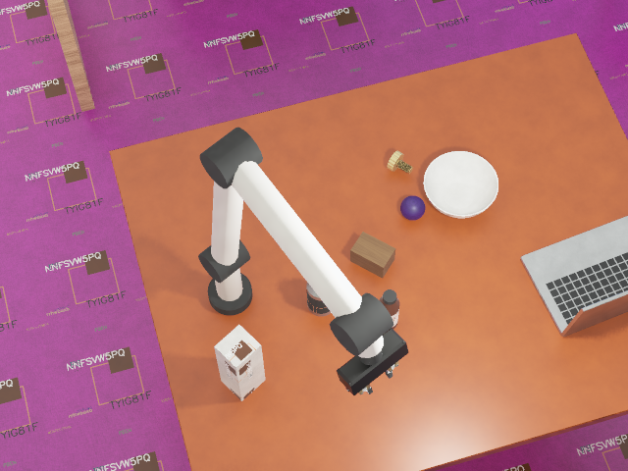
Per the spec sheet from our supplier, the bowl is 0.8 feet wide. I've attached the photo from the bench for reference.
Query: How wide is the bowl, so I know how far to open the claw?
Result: 0.8 feet
